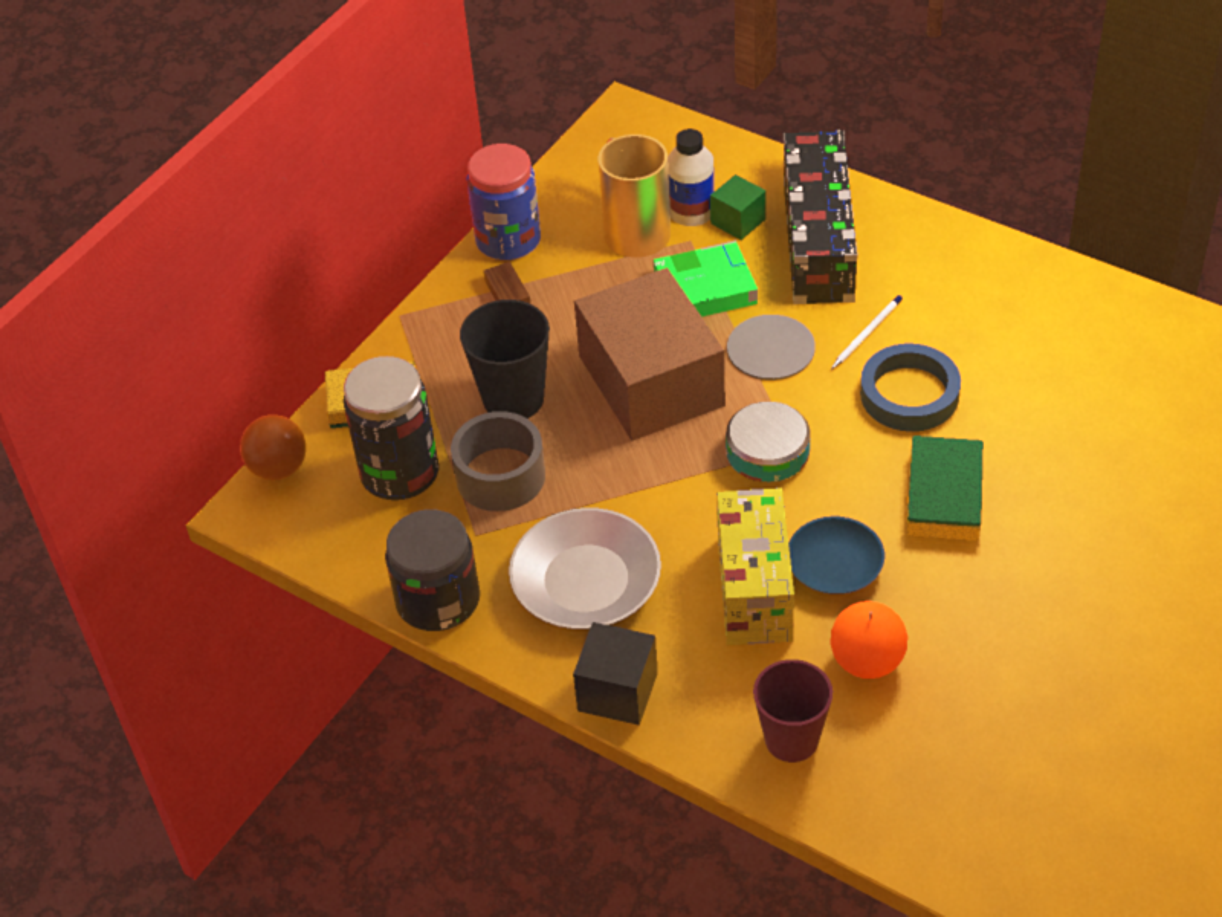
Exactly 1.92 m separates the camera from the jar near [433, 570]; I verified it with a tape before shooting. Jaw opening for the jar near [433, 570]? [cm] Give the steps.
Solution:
Distance from the camera ≈ 192.0 cm (given)
Opposite edges: (389, 579), (474, 561)
Apparent size = √((474 - 389)² + (579 - 561)²) = 87 px
Focal length ≈ 2060 px
Actual size = distance from the camera × apparent size / focal length = 192.0 × 87 / 2060 = 8.1 cm
